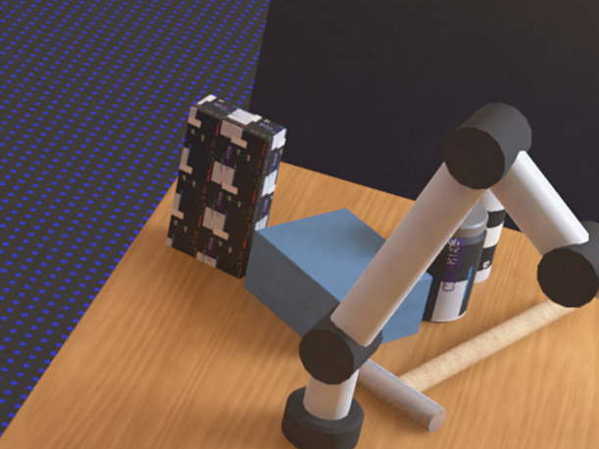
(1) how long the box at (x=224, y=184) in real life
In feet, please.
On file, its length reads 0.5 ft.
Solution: 0.5
